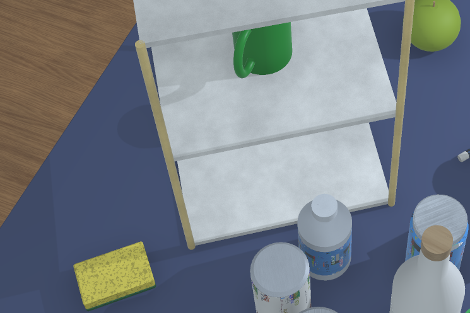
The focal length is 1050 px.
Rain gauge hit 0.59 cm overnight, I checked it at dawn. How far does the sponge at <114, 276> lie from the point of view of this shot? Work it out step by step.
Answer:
Actual span: about 6.0 cm
Endpoints: (106, 253), (122, 299)
Span in pixels = sqrt((122 - 106)^2 + (299 - 253)^2) = 49 px
Depth = focal length * actual span / span in pixels = 1050 * 6.0 / 49 = 128.6 cm
